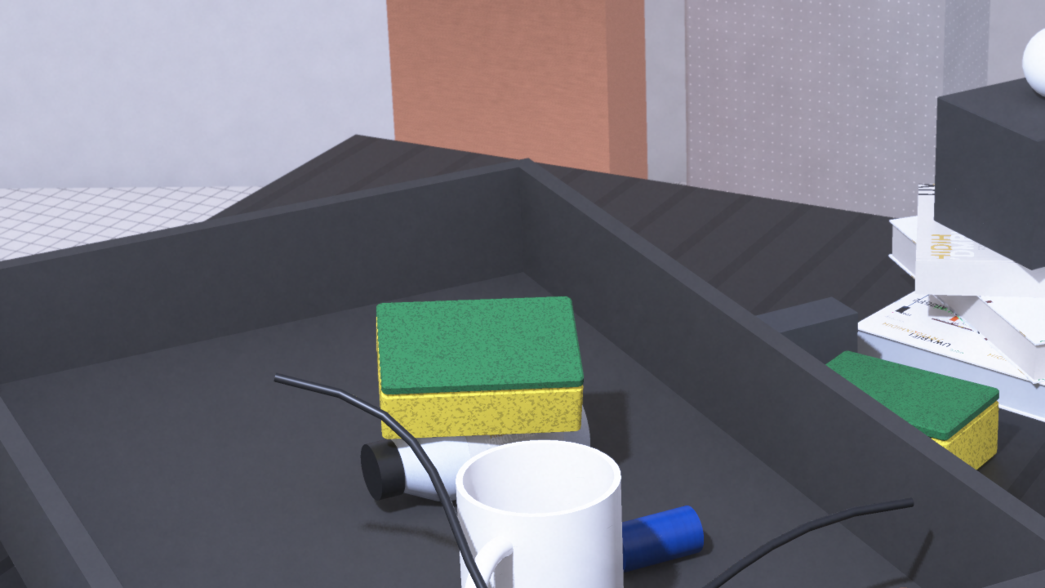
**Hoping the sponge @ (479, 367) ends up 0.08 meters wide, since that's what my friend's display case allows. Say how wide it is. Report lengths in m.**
0.07

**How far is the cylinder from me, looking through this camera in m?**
1.21

